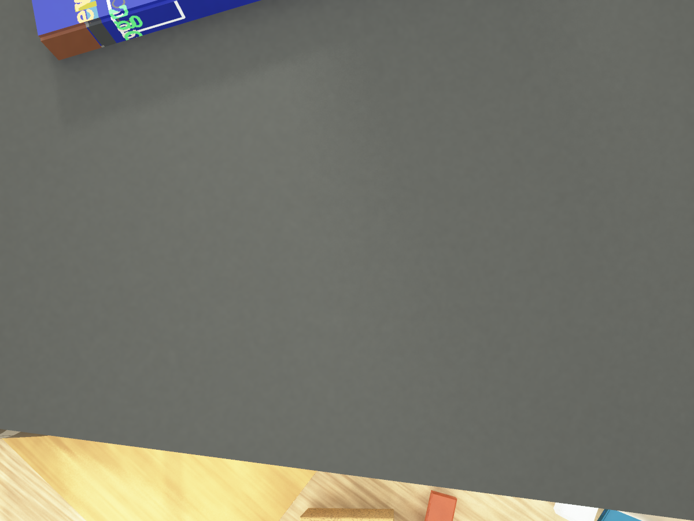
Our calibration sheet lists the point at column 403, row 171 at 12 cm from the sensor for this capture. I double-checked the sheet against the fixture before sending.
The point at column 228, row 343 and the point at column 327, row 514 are 29 cm apart.
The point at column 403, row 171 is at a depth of 12 cm.
